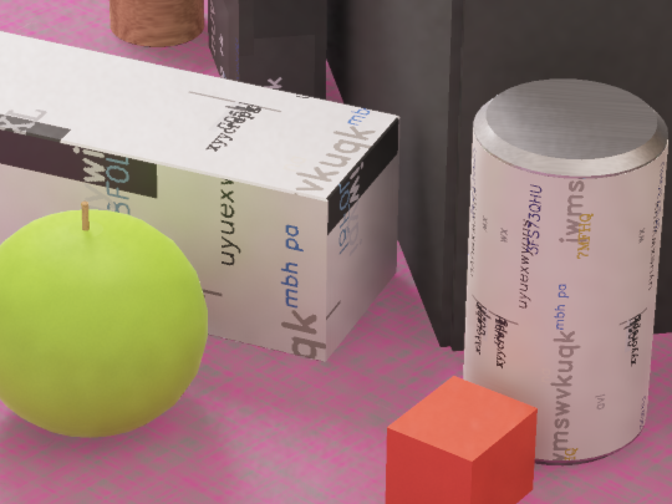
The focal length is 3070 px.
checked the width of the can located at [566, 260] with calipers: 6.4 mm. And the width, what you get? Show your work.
6.4 mm can't be right, so I'll go by the picture.
Distance from the camera ≈ 105.1 cm
Edge pixels: (468, 267), (655, 276)
Span in the image = √((655 - 468)² + (276 - 267)²) = 187 px
Physical span = distance from the camera × span in the image / focal length = 105.1 × 187 / 3070 = 6.4 cm
